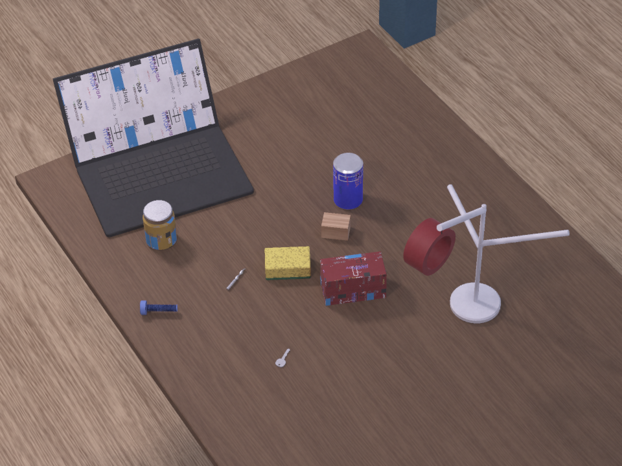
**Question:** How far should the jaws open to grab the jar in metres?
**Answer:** approx. 0.07 m

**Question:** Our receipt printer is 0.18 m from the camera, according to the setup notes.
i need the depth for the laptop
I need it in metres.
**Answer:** approx. 3.67 m

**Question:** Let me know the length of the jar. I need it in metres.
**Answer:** approx. 0.11 m

